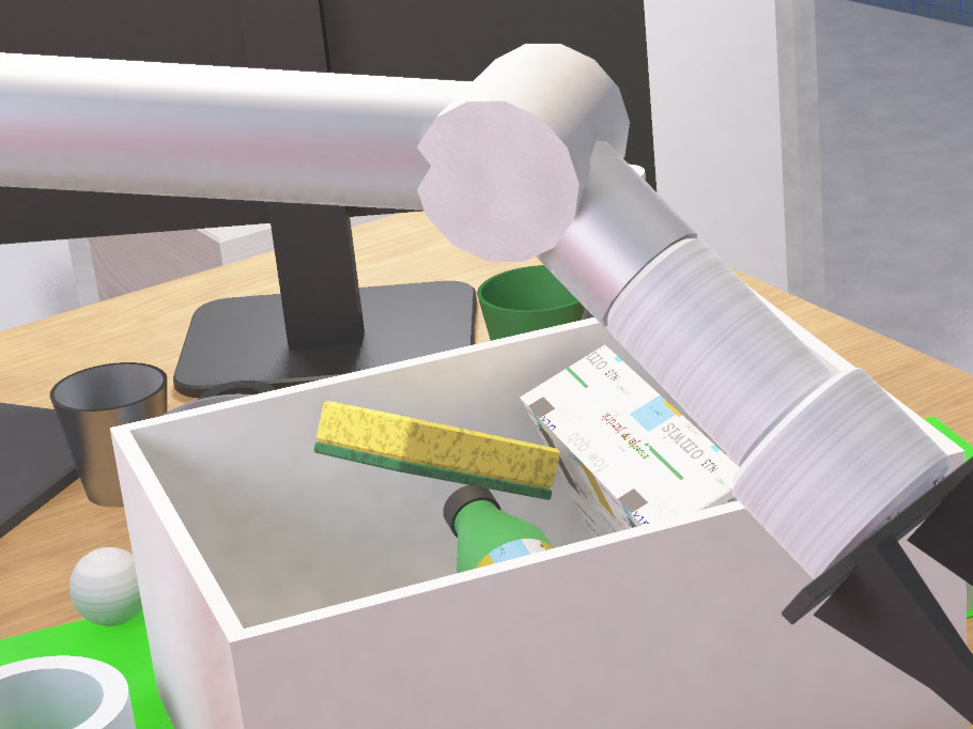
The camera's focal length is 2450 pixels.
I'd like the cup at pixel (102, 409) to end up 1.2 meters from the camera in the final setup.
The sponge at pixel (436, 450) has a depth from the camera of 1.3 meters.
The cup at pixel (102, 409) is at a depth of 1.6 meters.
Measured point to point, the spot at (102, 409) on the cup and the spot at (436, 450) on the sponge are 0.4 meters apart.
